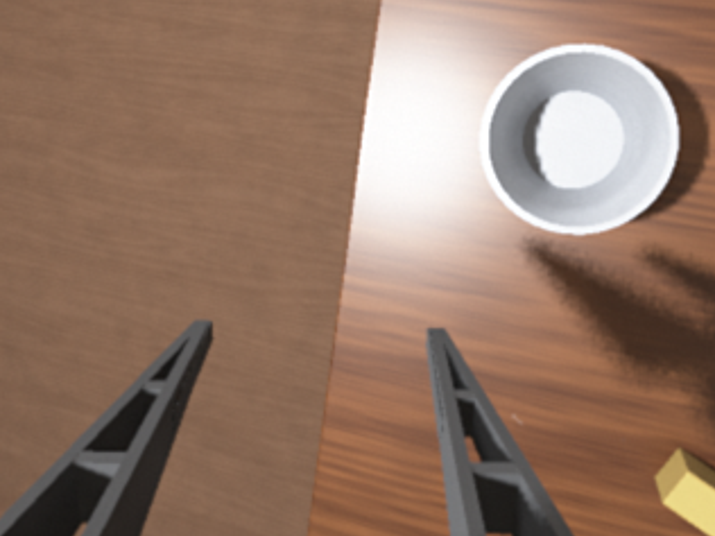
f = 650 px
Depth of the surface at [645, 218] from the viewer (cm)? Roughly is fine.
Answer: 36 cm
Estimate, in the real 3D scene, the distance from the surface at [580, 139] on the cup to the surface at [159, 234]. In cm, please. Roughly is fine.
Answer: 118 cm
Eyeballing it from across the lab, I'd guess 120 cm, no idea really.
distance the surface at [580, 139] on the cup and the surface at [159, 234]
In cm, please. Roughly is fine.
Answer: 118 cm
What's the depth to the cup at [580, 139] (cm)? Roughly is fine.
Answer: 36 cm
